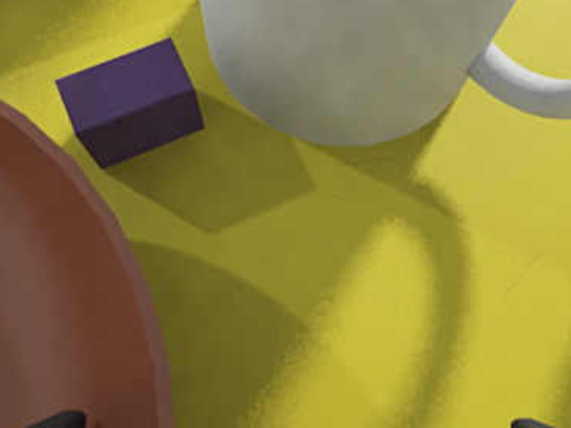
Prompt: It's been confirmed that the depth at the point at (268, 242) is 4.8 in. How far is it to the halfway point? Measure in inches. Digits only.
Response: 2.4

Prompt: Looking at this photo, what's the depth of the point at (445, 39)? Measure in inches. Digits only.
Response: 3.7

